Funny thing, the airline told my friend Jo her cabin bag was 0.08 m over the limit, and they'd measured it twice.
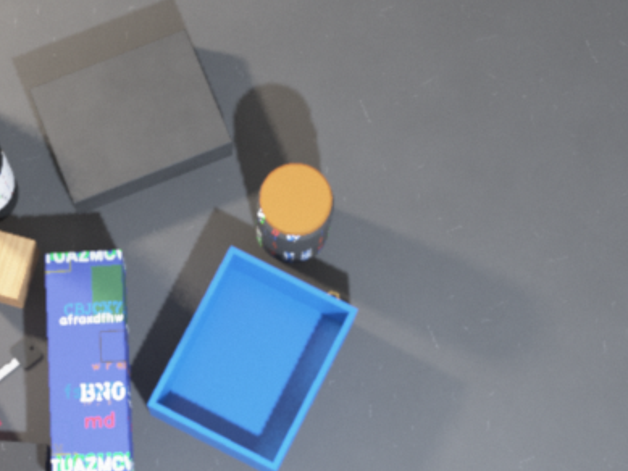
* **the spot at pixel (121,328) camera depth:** 1.6 m
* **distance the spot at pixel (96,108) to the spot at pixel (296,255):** 0.22 m
